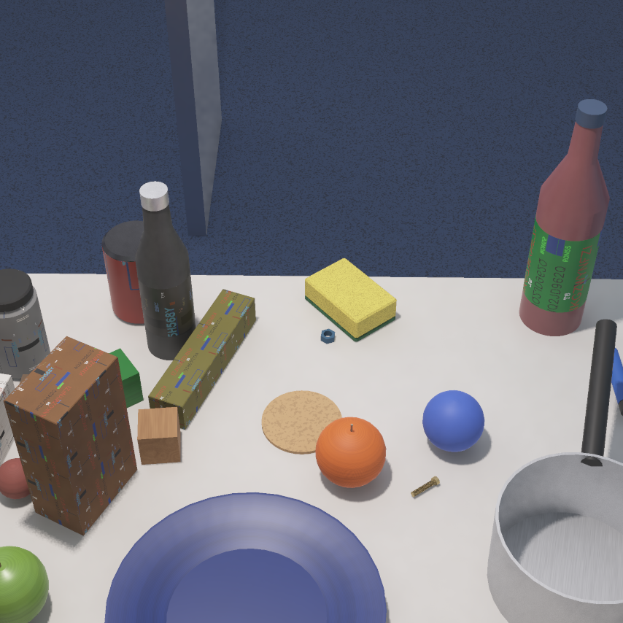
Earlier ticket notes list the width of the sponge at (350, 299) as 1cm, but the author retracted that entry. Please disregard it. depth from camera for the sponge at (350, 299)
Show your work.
Actual span ≈ 7.2 cm
Endpoints: (331, 320), (368, 277)
Span in the image = √((368 - 331)² + (320 - 277)²) = 57 px
Focal length ≈ 1110 px
Distance from the camera = focal length × actual span / span in the image = 1110 × 7.2 / 57 = 140.2 cm
